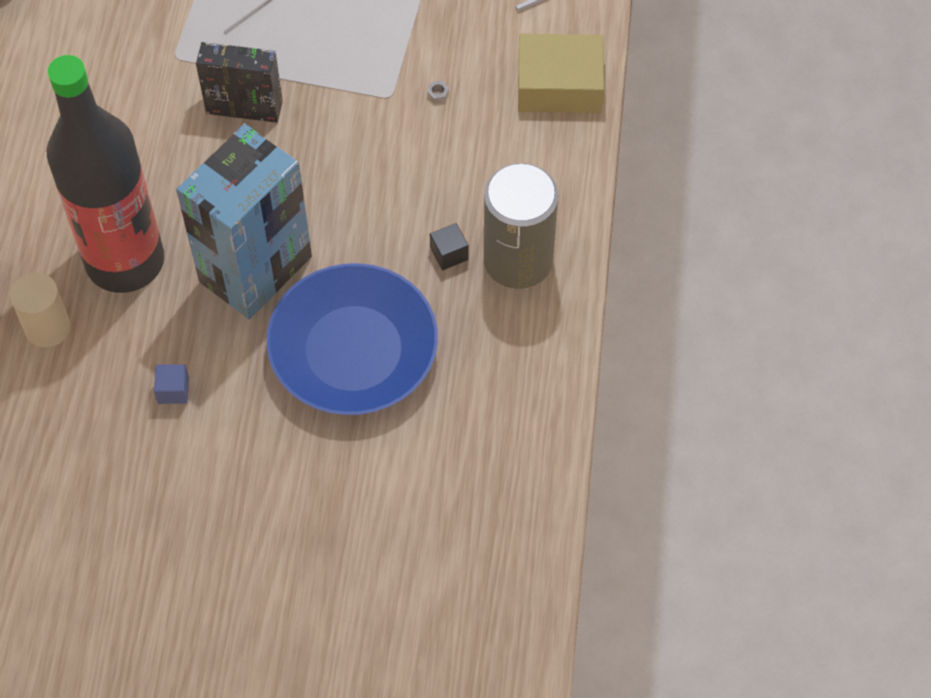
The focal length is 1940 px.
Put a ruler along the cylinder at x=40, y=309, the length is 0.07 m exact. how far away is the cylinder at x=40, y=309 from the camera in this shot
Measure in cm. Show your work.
Actual size ≈ 7.0 cm (as stated)
Edge pixels: (25, 274), (55, 344)
Size in pixels = √((55 - 25)² + (344 - 274)²) = 76 px
Distance = focal length · actual size / size in pixels = 1940 · 7.0 / 76 = 178.7 cm
